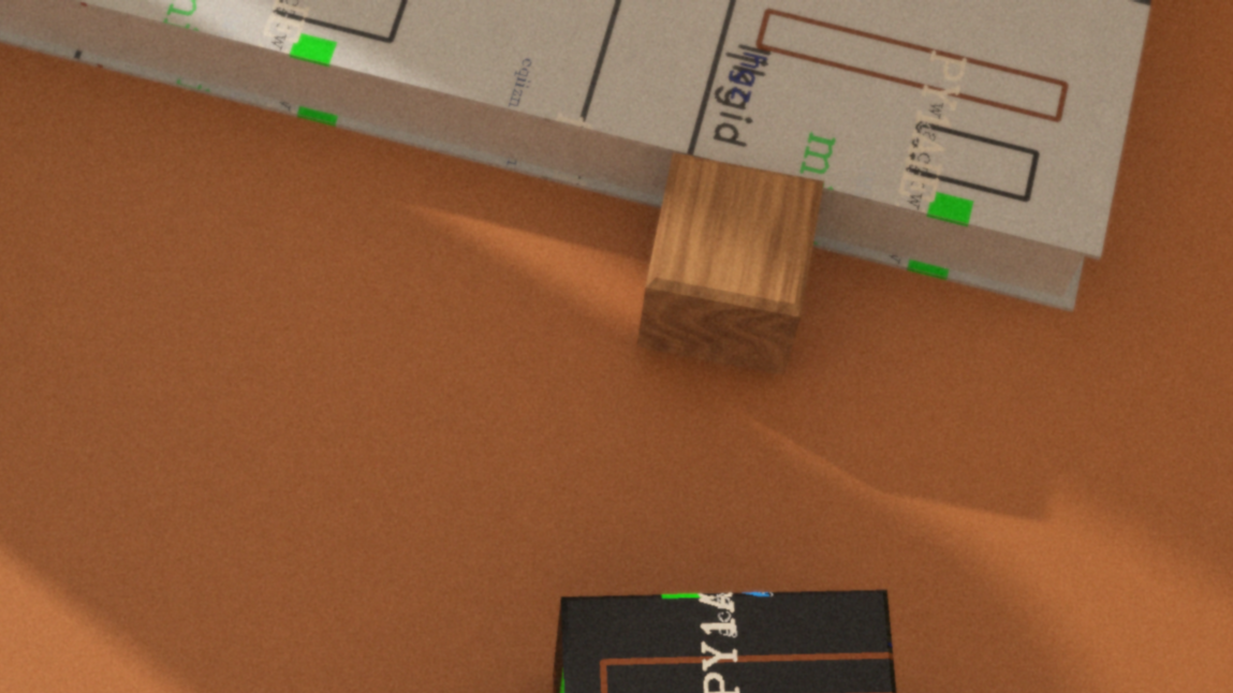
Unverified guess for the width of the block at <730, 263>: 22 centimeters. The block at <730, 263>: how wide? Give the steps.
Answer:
Depth: about 35.1 cm
Endpoints: (653, 249), (806, 278)
Span in the image = sqrt((806 - 653)^2 + (278 - 249)^2) = 156 px
Focal length: about 2430 px
Physical span = depth * span in the image / focal length = 35.1 * 156 / 2430 = 2.3 cm
